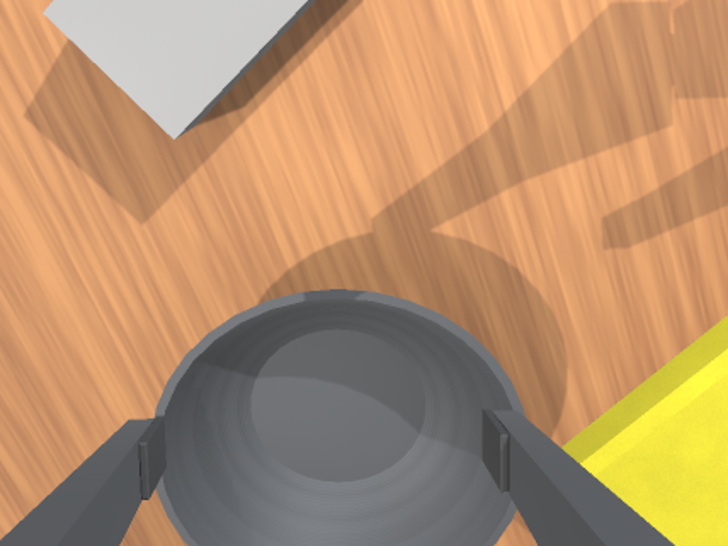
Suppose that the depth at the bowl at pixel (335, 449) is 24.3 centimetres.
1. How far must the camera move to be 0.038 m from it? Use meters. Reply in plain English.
Going by the figure you gave, it's 0.205 m.
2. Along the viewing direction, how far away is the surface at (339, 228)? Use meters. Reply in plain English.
The camera is 0.216 m from the surface at (339, 228).
